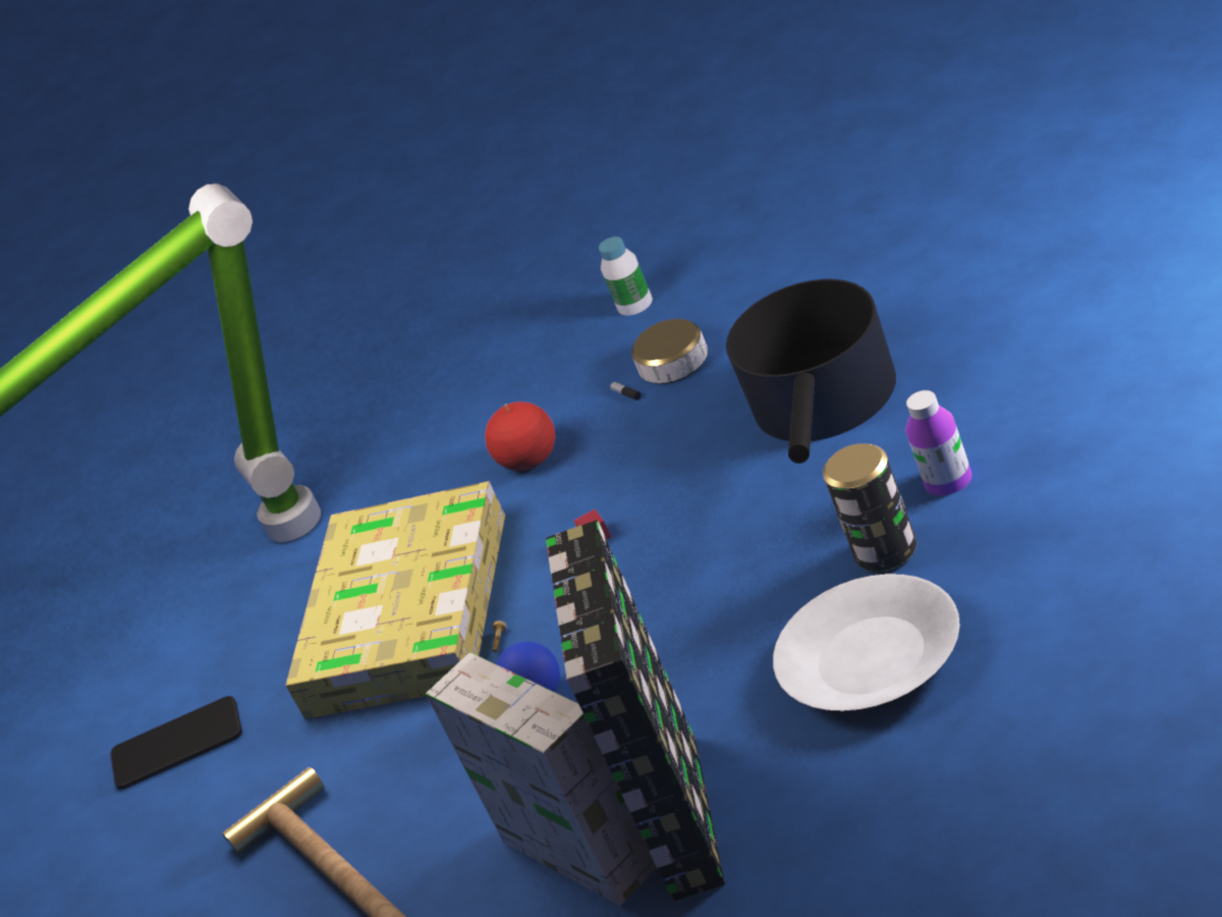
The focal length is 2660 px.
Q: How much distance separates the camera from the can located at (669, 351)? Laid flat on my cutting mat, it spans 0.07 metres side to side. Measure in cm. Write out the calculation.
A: True size = 7.0 cm, as given
Edge pixels: (635, 364), (702, 338)
Size in the image = √((702 - 635)² + (364 - 338)²) = 72 px
Depth = focal length × true size / size in the image = 2660 × 7.0 / 72 = 258.6 cm
